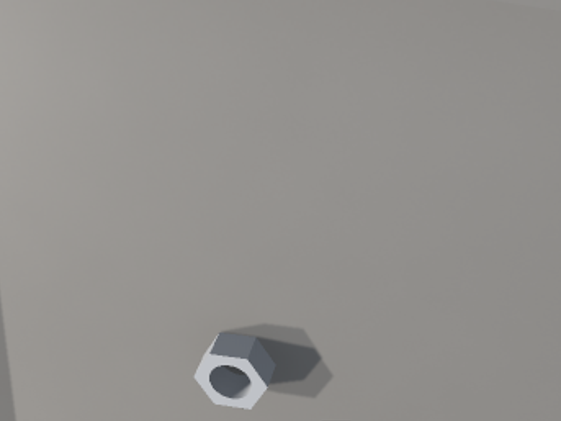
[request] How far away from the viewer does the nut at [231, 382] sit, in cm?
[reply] 20.9
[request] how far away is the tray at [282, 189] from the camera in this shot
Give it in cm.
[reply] 18
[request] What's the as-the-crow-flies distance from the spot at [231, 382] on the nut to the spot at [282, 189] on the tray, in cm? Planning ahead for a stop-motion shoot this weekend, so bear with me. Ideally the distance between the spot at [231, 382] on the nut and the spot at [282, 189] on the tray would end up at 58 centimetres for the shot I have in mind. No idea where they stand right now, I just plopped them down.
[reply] 5.6
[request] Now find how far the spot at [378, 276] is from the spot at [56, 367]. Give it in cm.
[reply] 9.5
